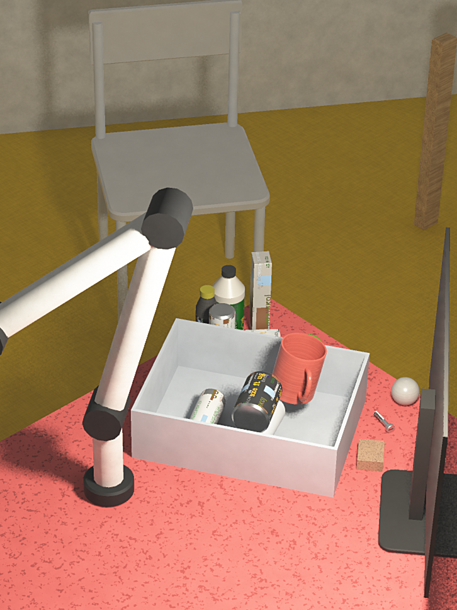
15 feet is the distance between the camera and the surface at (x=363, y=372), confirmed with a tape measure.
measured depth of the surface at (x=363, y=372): 15 feet
